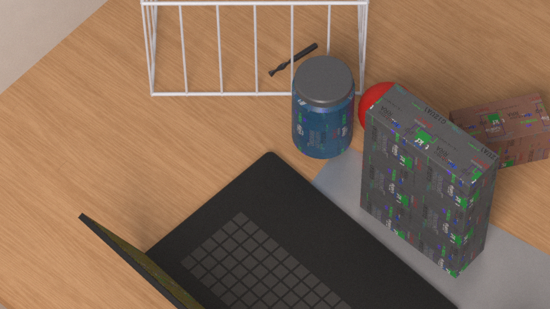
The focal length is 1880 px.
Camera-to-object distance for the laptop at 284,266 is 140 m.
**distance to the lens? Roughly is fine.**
It looks closer to 2.5 m, so I'd double-check that 140 m.

